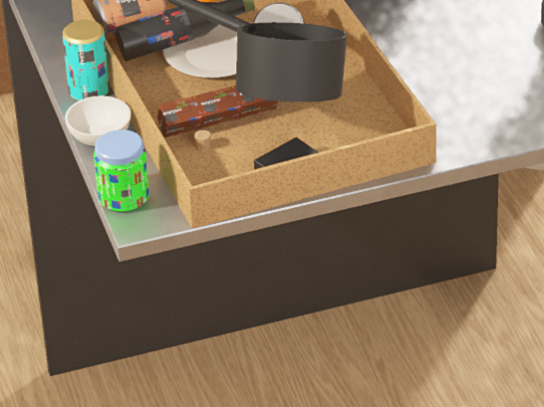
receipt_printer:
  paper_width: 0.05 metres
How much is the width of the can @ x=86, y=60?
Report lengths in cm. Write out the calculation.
Depth ≈ 380.0 cm
Edge pixels: (66, 61), (106, 57)
Span in pixels = √((106 - 66)² + (61 - 57)²) = 40 px
Focal length ≈ 2380 px
Real span = depth × span in pixels / focal length = 380.0 × 40 / 2380 = 6.4 cm
